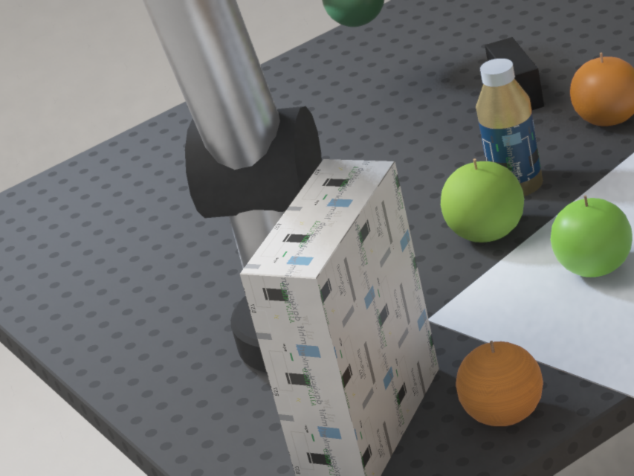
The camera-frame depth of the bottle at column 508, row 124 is 1.65m.
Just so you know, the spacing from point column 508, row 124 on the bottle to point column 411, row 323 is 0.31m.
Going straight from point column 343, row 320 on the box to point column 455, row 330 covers 0.25m.
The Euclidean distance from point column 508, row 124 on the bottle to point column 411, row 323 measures 0.31m.
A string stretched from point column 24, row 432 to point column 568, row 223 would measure 1.34m.
